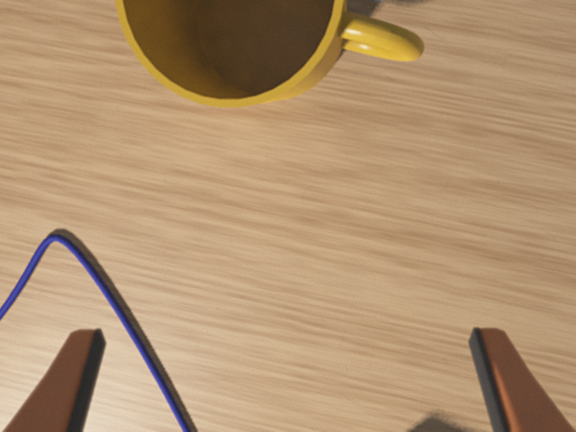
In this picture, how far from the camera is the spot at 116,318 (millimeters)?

366 mm

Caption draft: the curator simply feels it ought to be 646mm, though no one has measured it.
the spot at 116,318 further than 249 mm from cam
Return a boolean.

true

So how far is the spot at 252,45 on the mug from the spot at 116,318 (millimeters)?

190 mm

